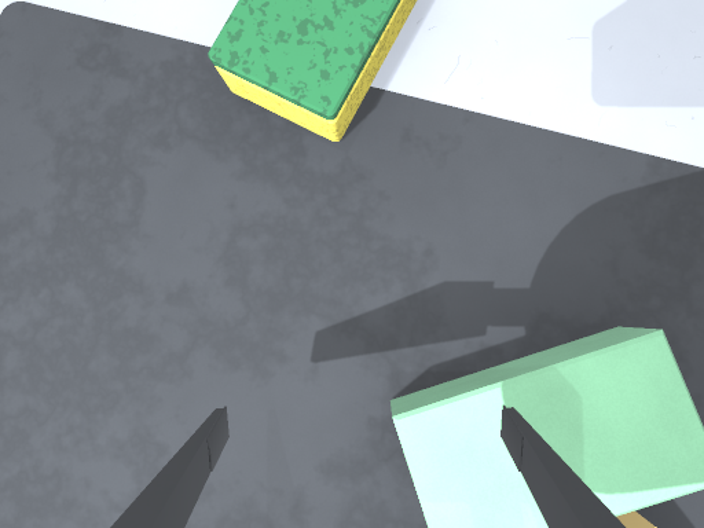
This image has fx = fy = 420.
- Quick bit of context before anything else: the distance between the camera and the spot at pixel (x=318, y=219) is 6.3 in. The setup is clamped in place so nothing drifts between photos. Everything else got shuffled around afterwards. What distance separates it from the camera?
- 6.3 in
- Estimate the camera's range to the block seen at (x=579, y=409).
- 4.8 in
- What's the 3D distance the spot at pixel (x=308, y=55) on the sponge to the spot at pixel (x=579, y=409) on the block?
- 5.5 in
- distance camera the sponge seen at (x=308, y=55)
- 5.6 in
